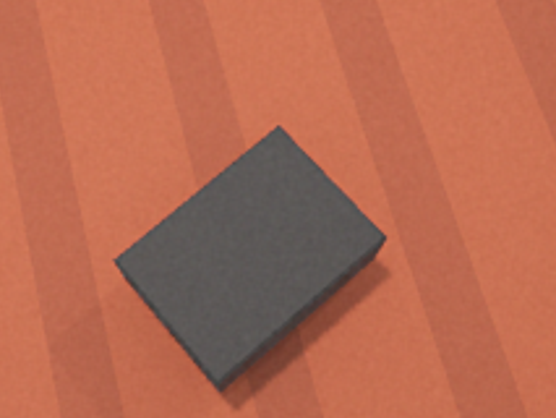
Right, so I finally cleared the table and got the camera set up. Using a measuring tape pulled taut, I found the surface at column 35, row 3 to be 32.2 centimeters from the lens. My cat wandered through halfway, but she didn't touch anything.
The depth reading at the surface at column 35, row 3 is 32.2 centimeters.
